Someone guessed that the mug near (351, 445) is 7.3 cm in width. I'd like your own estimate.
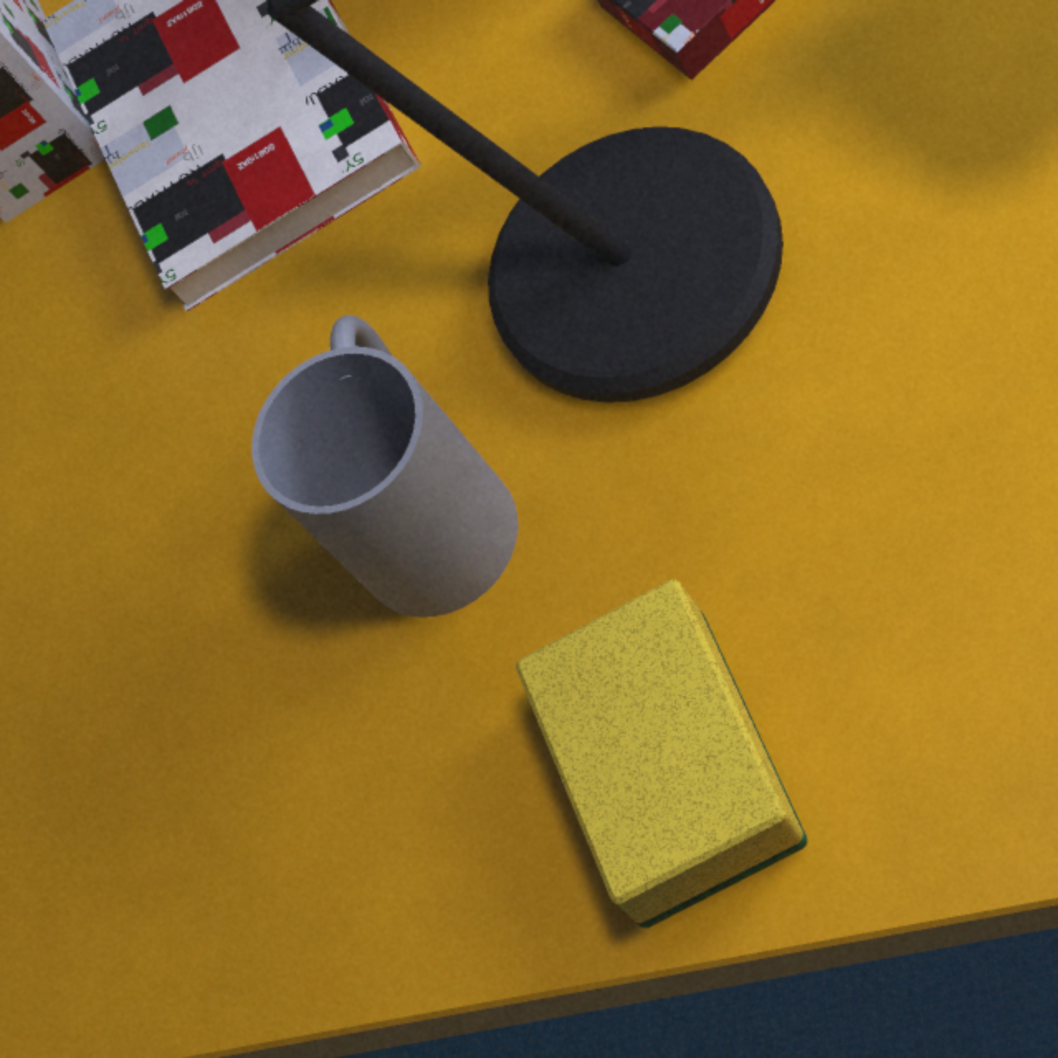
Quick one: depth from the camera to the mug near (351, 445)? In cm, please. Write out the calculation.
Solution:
Actual span ≈ 6.9 cm
Edge pixels: (323, 544), (448, 419)
Span in pixels = √((448 - 323)² + (544 - 419)²) = 177 px
Focal length ≈ 2670 px
Depth = focal length × actual span / span in pixels = 2670 × 6.9 / 177 = 104.1 cm
